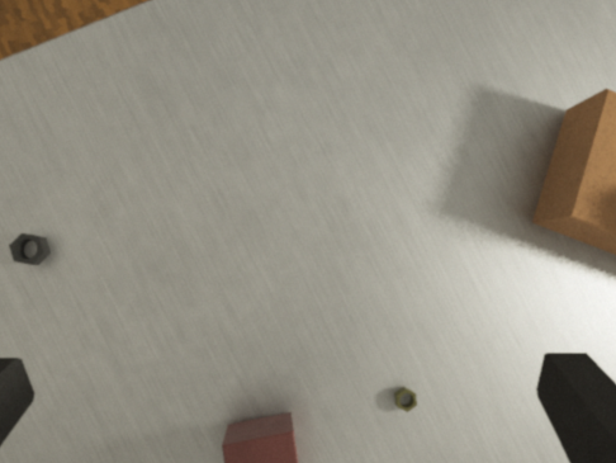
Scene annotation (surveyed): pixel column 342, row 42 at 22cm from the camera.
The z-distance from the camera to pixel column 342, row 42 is 22cm.
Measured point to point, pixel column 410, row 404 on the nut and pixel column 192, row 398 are 10cm apart.
